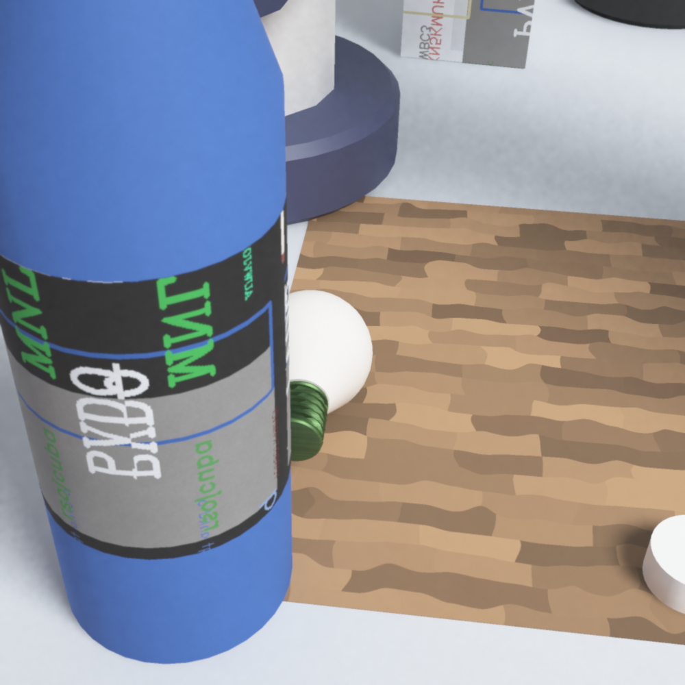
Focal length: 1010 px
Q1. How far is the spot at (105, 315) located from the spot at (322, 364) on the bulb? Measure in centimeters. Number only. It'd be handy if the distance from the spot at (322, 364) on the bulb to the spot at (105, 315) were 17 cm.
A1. 11.8

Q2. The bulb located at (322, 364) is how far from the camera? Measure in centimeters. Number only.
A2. 29.2

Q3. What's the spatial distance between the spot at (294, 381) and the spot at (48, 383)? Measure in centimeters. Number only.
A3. 10.3

